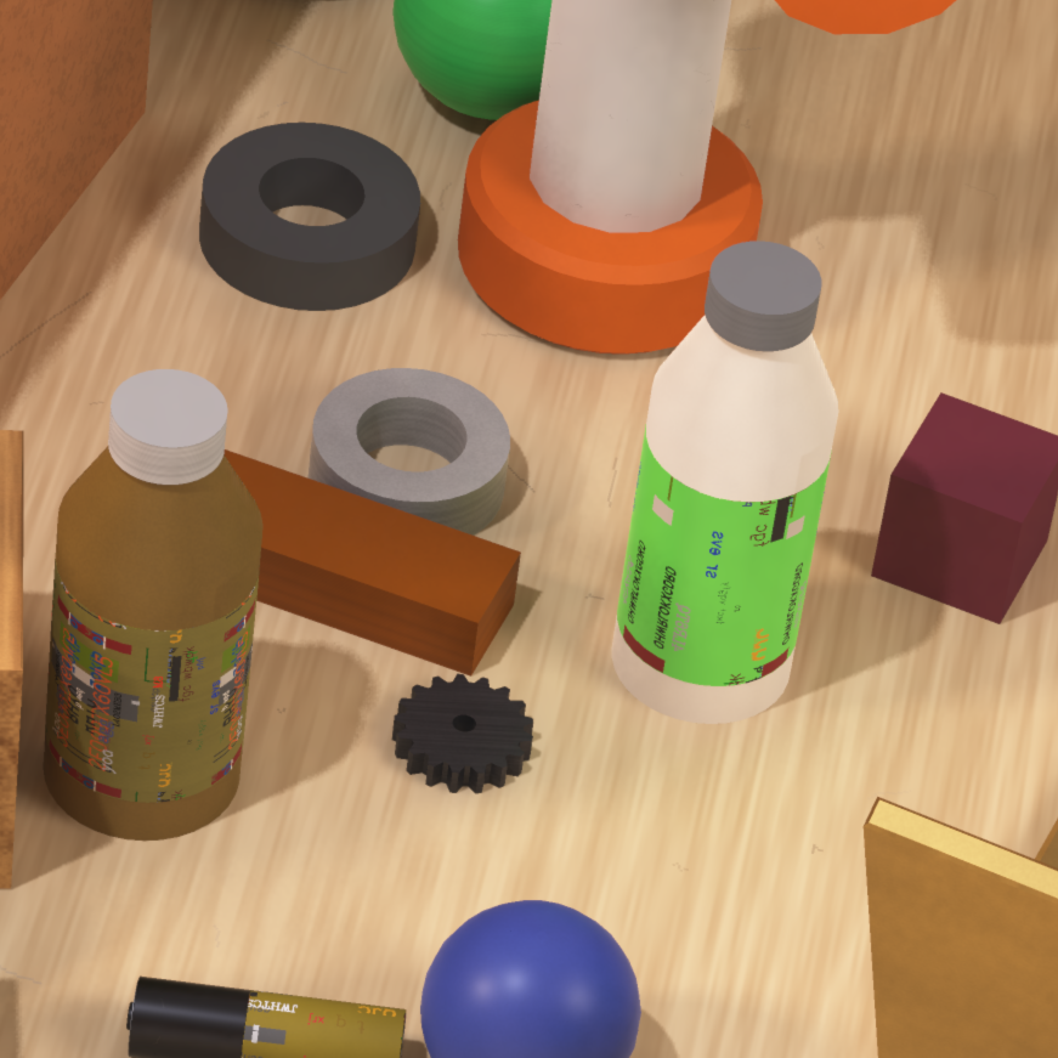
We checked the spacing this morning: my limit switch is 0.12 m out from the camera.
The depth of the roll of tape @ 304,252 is 1.66 m.
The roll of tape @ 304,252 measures 0.06 m across.
